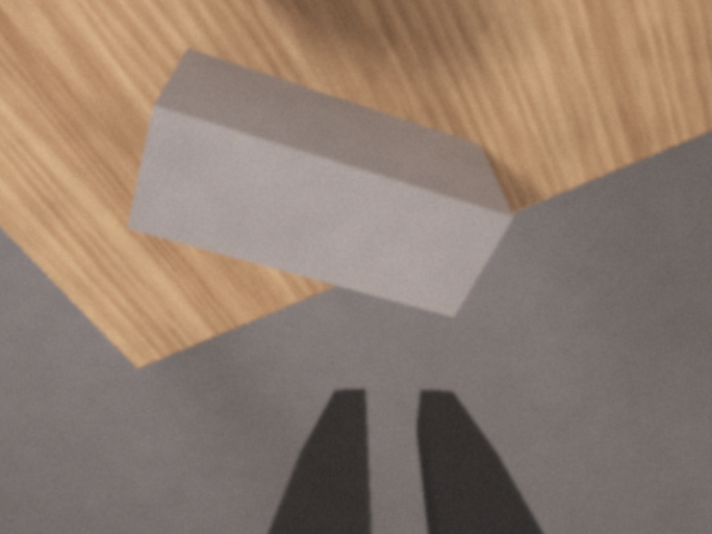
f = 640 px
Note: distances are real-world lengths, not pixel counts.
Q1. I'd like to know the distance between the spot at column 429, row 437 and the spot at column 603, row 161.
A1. 13.6 cm

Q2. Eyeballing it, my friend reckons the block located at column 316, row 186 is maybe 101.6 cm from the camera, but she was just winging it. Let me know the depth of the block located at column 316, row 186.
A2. 16.2 cm

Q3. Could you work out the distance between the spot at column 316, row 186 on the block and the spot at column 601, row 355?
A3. 110 cm

